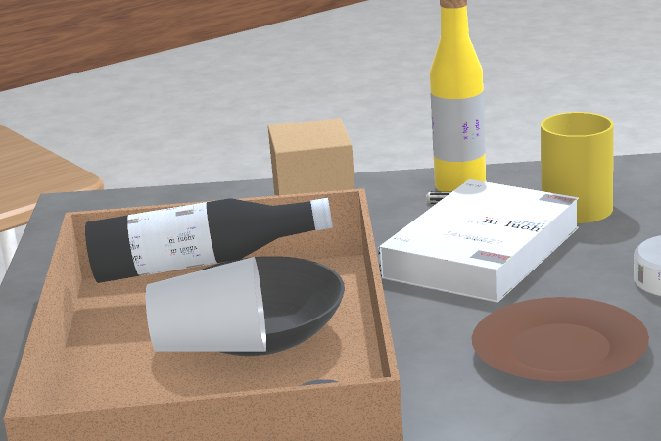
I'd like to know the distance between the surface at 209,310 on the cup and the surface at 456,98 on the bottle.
I'd say 20.1 in.

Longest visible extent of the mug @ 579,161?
Approximately 5 in.

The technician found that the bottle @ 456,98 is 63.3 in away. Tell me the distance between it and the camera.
The camera is 63.3 in from the bottle @ 456,98.

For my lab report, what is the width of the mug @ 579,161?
3 in wide.

